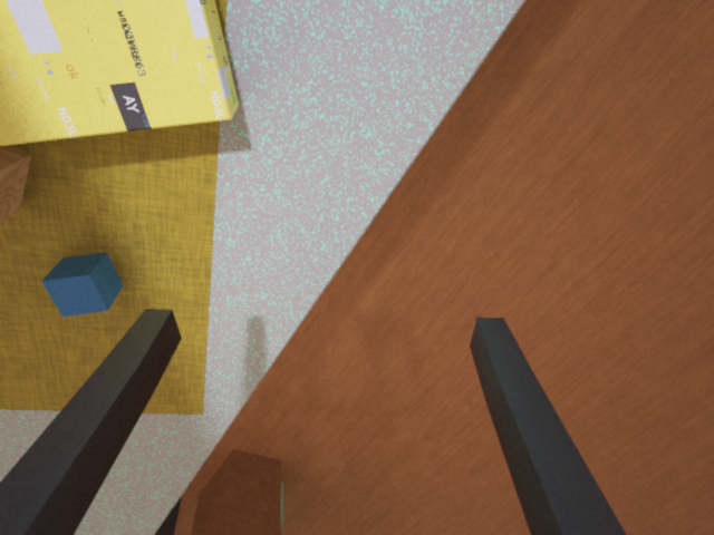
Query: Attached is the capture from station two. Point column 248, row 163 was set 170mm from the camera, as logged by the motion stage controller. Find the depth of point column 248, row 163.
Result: 170mm
